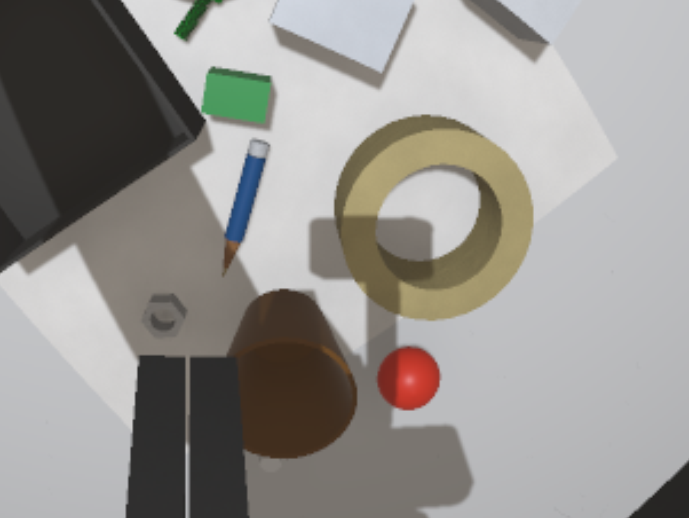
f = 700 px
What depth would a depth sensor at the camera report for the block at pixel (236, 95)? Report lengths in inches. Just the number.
15

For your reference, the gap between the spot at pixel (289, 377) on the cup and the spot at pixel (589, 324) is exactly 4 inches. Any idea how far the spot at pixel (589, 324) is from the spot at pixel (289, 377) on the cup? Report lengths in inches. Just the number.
4

